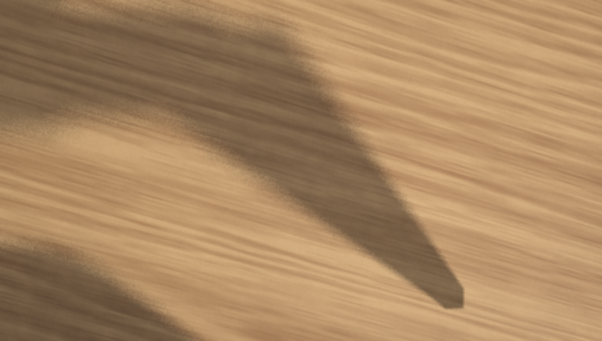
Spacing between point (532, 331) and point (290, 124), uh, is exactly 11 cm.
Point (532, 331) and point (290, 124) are 11 cm apart.
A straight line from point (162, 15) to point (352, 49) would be 6 cm long.
